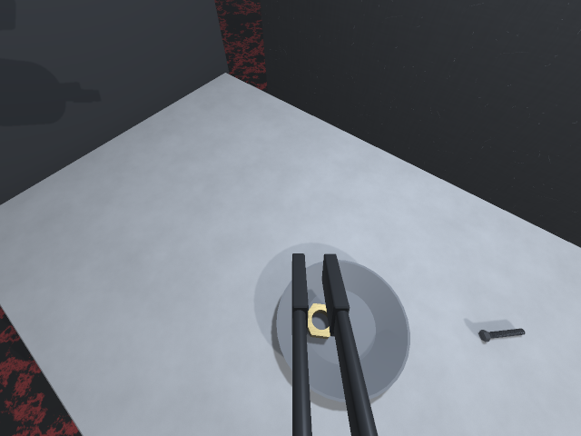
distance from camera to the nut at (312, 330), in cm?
32 cm
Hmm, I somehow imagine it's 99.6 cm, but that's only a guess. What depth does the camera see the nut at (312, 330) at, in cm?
32 cm
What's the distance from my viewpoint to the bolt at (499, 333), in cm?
33.2 cm
